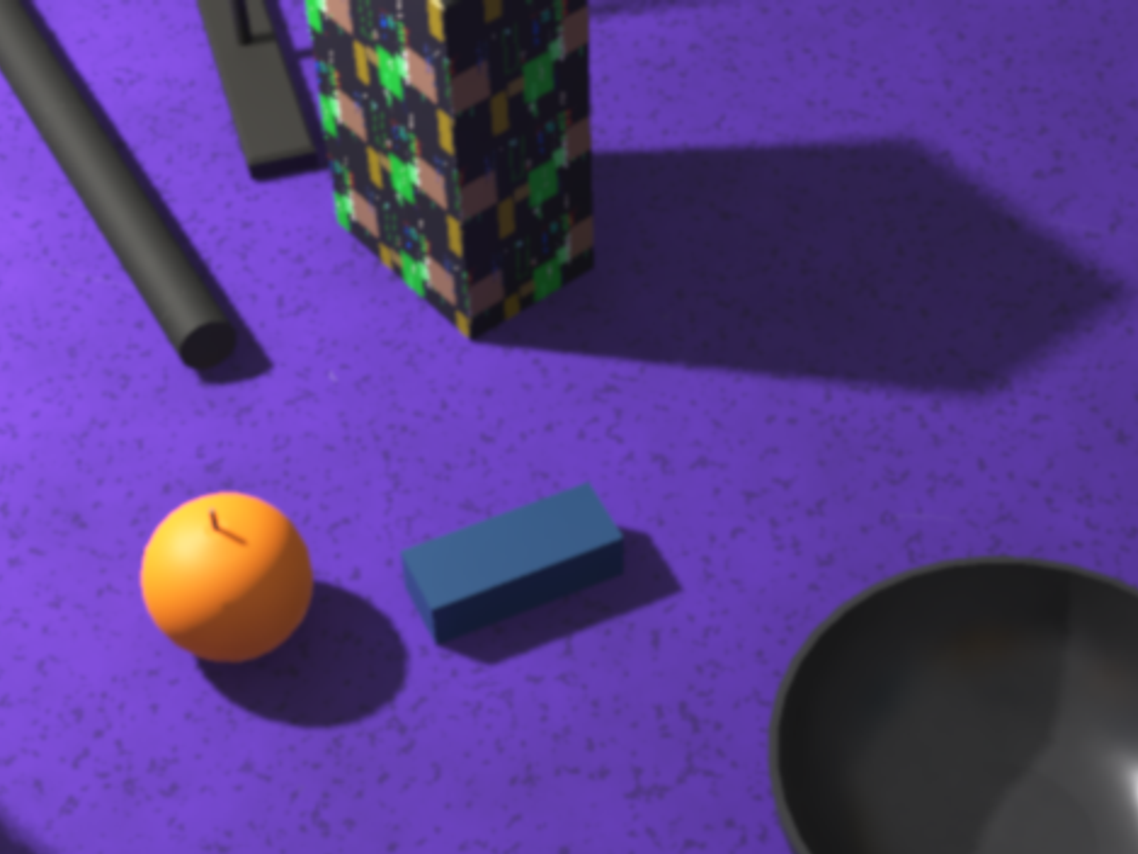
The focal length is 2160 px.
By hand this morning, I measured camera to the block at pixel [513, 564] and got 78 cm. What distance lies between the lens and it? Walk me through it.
Depth ~ 78.0 cm, as given
No estimate is needed, so the answer is 78.0 cm.
